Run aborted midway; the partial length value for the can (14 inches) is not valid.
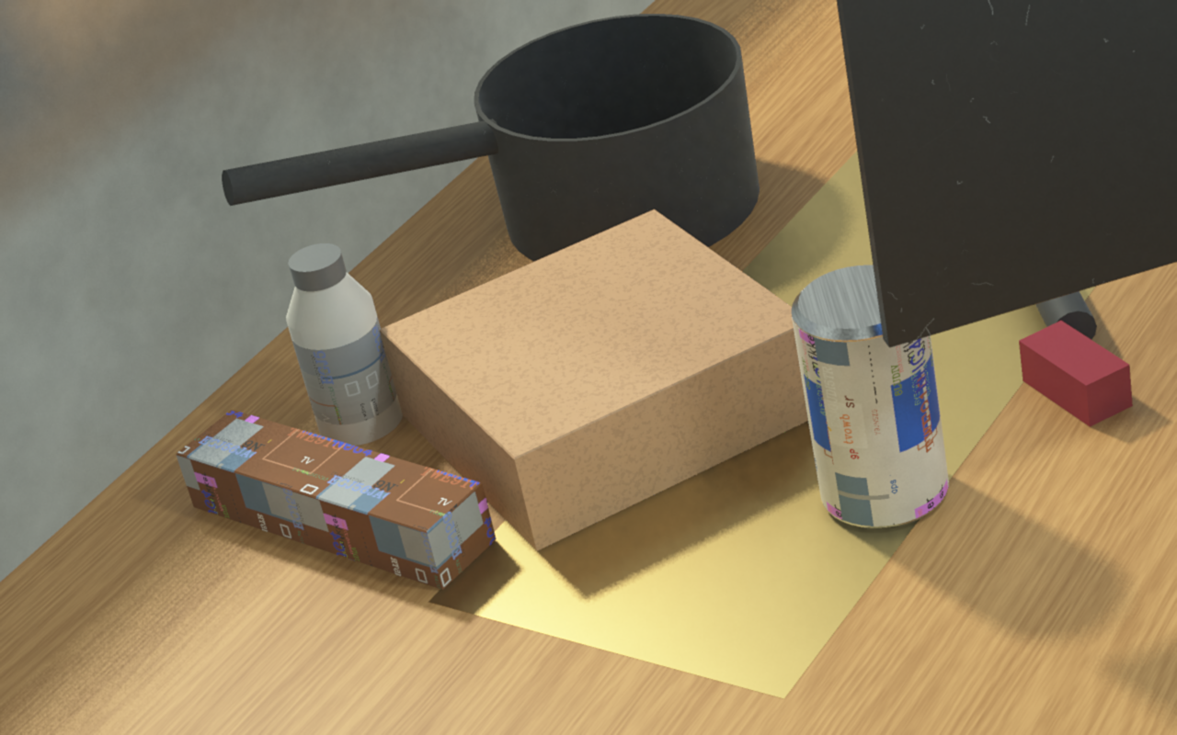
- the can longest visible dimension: 5.3 inches
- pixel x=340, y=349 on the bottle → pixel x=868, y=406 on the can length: 12.7 inches
